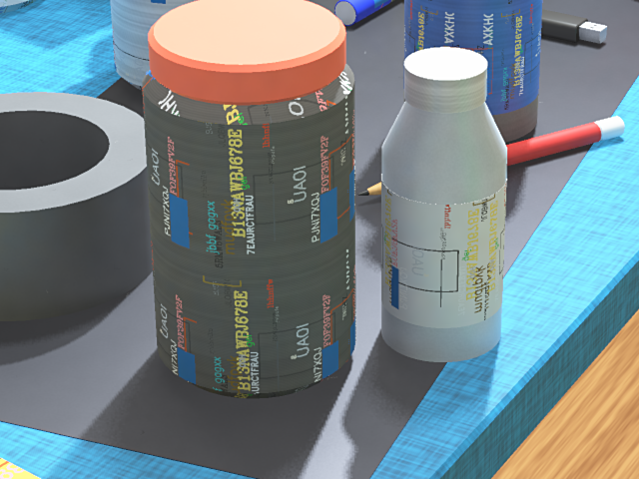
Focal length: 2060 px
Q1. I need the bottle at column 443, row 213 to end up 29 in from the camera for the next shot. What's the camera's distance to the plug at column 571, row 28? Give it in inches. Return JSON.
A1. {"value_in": 41.3}

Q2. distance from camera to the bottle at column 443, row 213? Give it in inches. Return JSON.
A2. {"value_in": 29.4}

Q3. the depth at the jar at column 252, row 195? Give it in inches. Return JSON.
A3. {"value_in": 28}

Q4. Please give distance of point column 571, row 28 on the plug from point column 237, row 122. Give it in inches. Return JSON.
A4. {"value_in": 15.3}

